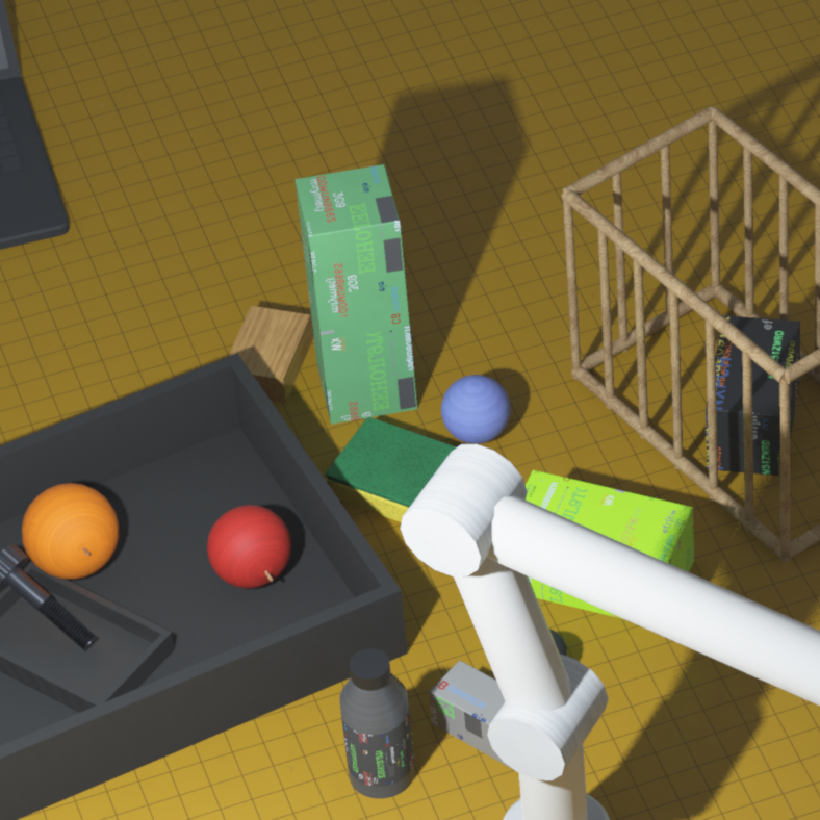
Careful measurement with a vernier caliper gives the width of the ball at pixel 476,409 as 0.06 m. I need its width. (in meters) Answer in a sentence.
That's given as 0.06 m.
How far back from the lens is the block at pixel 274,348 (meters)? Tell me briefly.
3.69 m.
